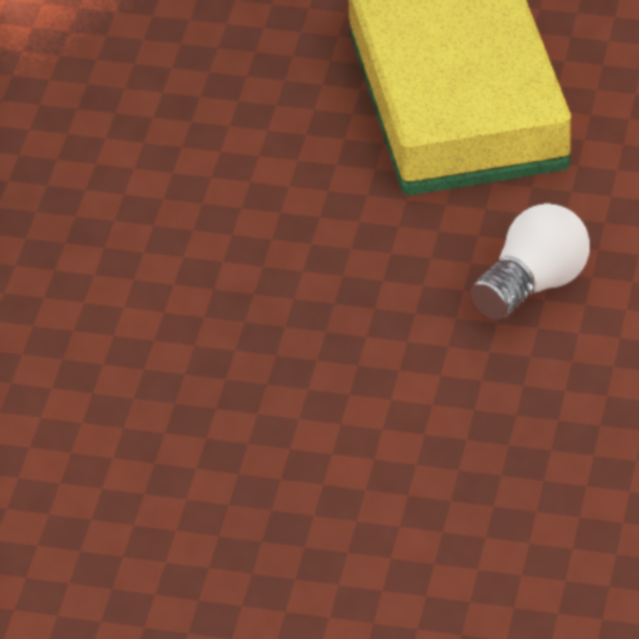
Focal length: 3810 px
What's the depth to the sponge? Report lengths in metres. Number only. 1.41
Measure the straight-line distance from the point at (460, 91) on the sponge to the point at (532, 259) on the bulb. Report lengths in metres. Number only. 0.09
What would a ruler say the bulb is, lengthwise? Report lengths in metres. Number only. 0.05
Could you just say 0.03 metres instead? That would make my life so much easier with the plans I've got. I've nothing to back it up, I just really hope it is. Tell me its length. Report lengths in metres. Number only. 0.05
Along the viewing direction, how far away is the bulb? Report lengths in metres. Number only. 1.35
